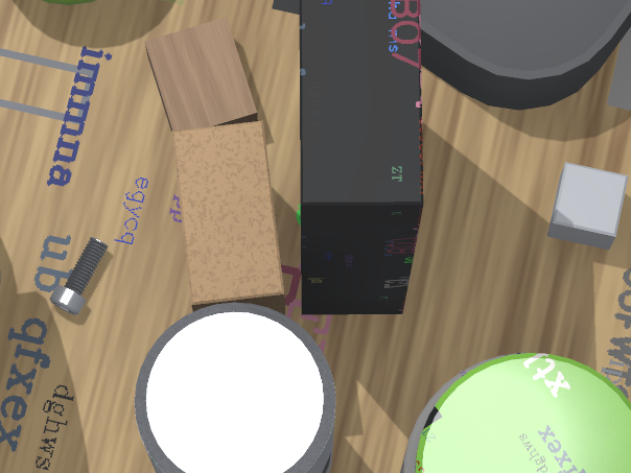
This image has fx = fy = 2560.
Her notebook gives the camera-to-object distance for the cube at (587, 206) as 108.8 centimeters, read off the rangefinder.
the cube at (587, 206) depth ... 108.8 centimeters
